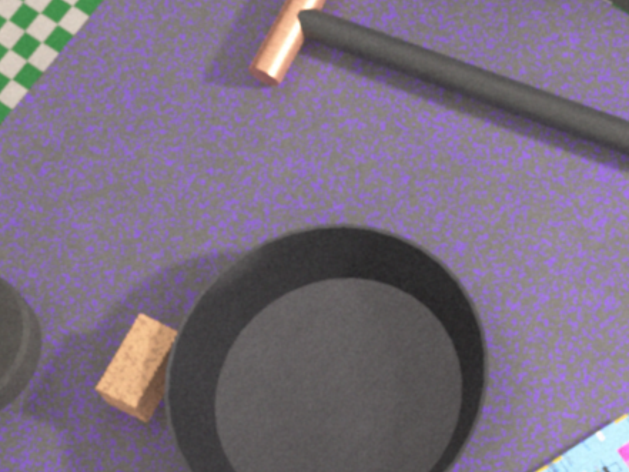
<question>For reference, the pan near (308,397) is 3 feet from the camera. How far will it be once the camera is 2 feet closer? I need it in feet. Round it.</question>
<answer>That comes to 1 foot.</answer>
